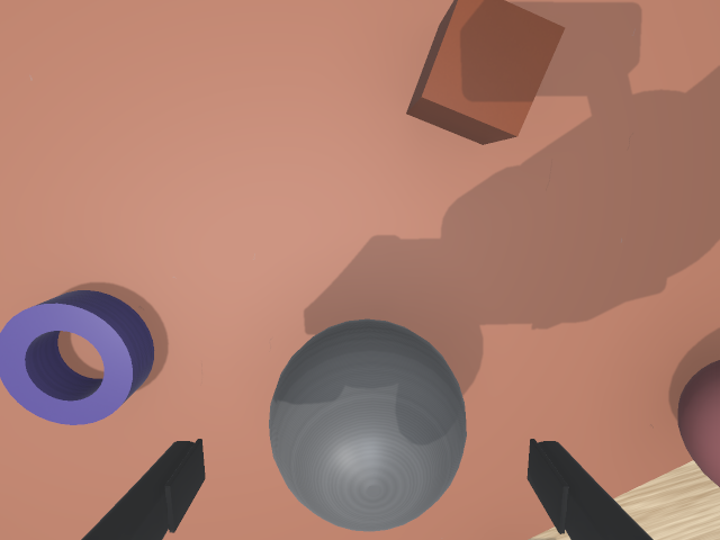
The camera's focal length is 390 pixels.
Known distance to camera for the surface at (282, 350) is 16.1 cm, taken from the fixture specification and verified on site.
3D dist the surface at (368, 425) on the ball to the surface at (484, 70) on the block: 10.2 cm
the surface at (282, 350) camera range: 16.1 cm
